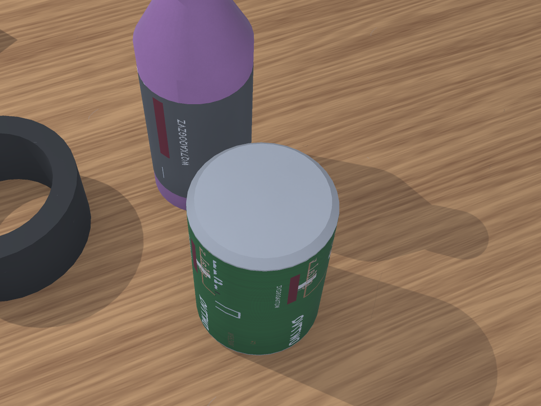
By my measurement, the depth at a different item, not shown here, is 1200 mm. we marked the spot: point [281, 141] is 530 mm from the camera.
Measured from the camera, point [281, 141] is 530 mm away.
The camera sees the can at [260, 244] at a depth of 345 mm.
